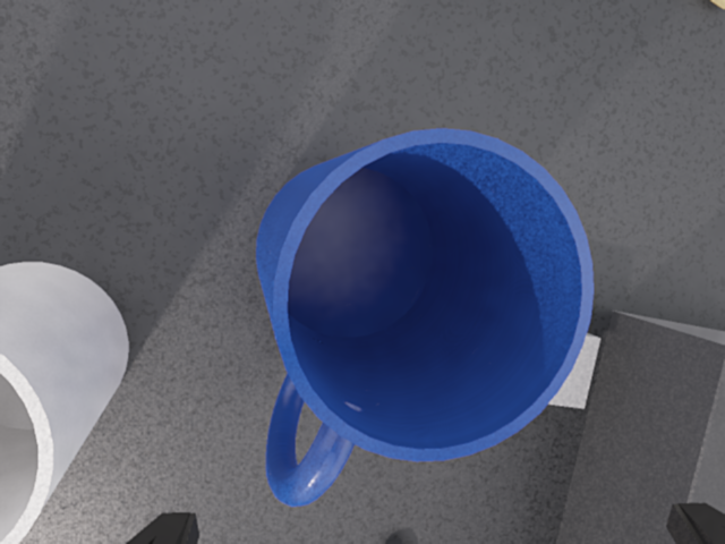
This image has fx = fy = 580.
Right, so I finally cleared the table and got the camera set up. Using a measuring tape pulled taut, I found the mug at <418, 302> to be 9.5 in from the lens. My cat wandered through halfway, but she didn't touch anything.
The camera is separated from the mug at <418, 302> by 9.5 in.
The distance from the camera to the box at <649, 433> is 9.2 in.
